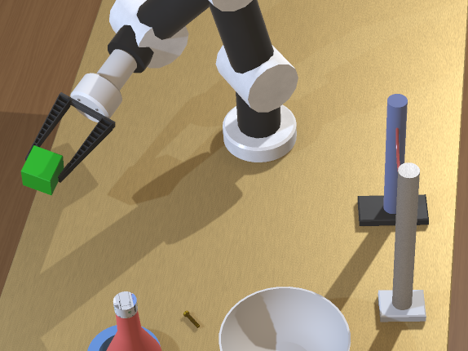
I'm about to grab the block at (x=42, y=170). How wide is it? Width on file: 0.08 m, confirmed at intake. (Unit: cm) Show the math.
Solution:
Physical size = 8.0 cm, as given
So the width is 8.0 cm.
